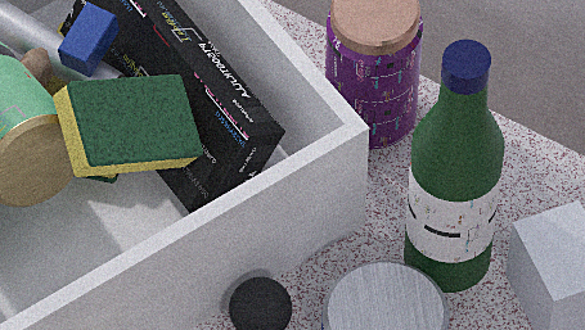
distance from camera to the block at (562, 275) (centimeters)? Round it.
163 cm
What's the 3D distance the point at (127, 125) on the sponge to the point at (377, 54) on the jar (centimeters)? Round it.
17 cm
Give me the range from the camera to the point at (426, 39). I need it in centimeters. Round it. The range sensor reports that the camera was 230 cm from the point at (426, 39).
230 cm
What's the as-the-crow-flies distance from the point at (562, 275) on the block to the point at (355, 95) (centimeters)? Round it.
20 cm
